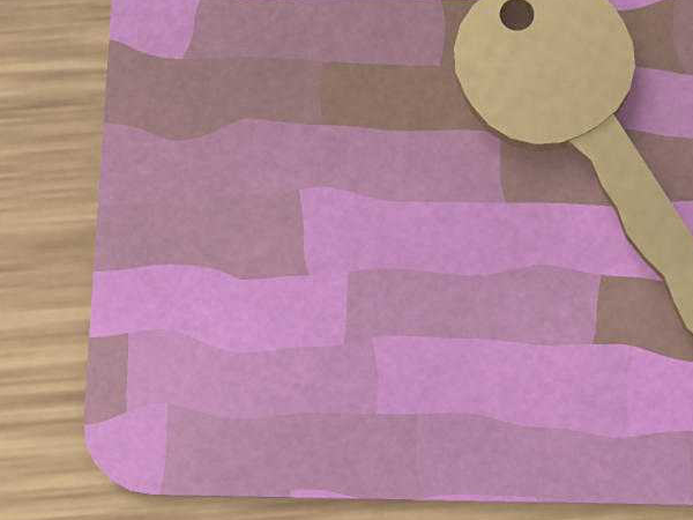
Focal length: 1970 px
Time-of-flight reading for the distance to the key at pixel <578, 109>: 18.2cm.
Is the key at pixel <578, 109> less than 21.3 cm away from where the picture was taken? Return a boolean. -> true
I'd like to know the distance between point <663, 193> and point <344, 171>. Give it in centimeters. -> 3 cm
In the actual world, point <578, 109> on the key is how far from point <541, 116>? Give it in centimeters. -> 0.4 cm
